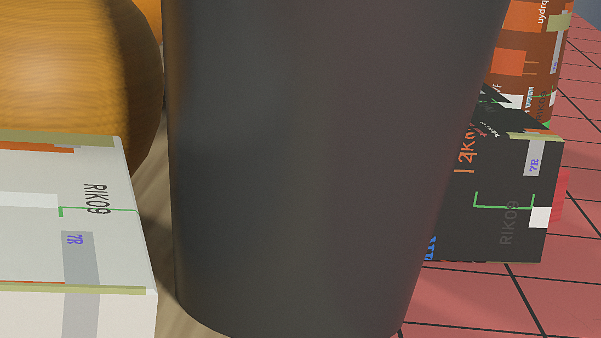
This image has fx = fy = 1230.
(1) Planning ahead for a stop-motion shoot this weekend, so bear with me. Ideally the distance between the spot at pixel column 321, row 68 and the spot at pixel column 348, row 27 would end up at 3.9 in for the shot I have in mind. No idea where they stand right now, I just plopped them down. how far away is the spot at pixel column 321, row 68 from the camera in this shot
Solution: ~10.2 in
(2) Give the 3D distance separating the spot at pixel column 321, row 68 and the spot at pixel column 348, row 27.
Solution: ~0.4 in
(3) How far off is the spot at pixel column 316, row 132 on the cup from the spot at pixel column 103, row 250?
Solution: ~2.2 in
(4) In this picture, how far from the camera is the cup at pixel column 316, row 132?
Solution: ~10.4 in
